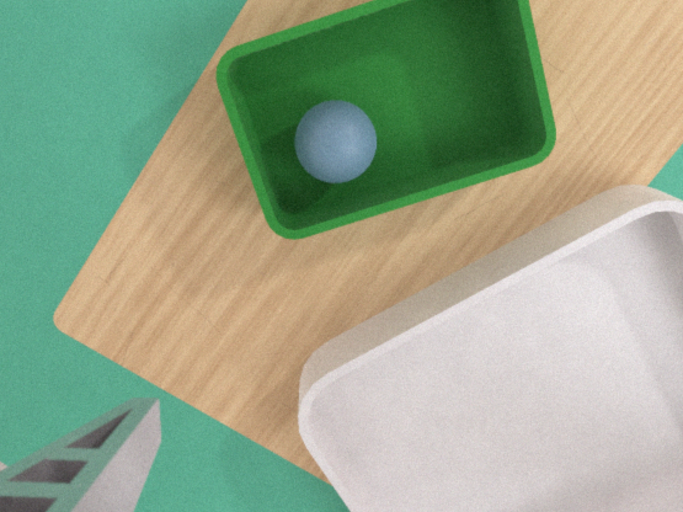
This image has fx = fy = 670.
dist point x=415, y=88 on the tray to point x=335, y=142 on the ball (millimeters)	66
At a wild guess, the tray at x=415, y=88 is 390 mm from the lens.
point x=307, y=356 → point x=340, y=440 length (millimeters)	62
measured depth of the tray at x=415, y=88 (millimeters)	367
